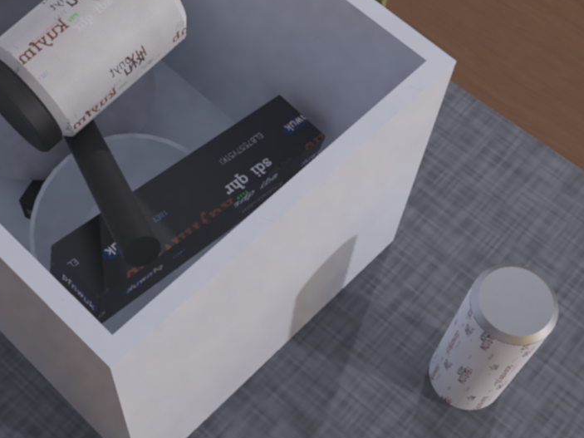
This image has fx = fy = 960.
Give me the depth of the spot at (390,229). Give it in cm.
The depth at the spot at (390,229) is 71.1 centimetres.
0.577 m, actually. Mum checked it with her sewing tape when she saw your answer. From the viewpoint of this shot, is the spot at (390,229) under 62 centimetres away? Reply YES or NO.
YES
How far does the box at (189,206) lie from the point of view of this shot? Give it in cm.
Relative to the camera, the box at (189,206) sits at a depth of 48.8 centimetres.
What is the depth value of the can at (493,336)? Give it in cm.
The distance from the camera to the can at (493,336) is 46.2 centimetres.
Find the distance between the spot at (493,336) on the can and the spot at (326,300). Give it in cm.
Going straight from the spot at (493,336) on the can to the spot at (326,300) covers 13.5 centimetres.
